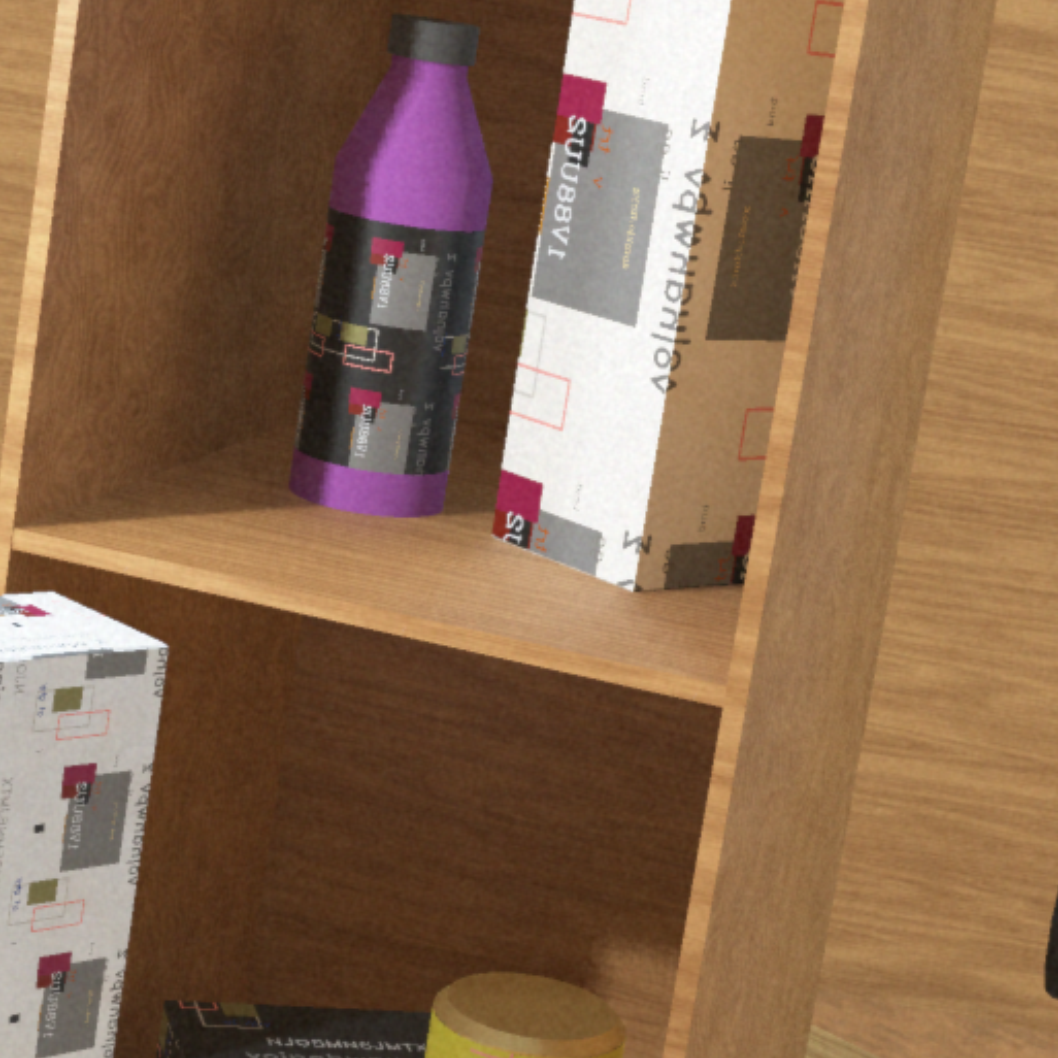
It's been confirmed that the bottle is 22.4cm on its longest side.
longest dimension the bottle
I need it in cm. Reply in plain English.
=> From what you told me, 22.4 centimetres.
